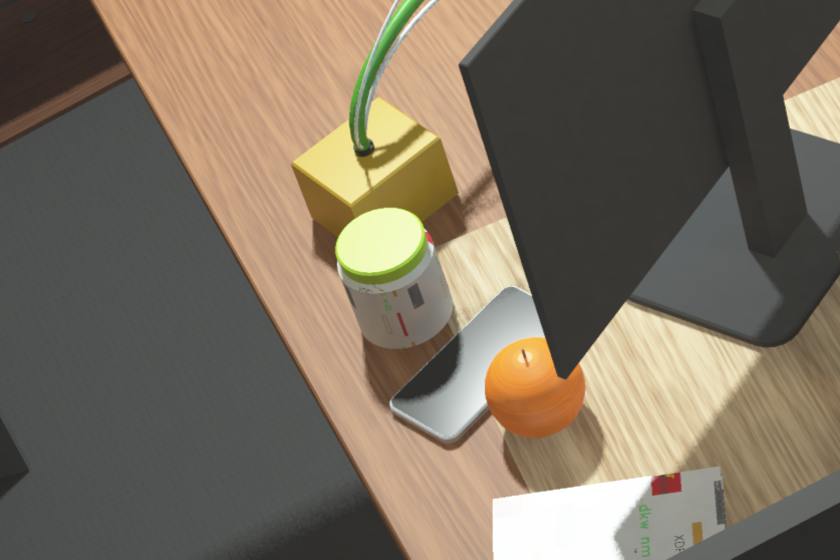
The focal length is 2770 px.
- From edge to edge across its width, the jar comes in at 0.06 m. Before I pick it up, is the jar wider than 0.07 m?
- No.
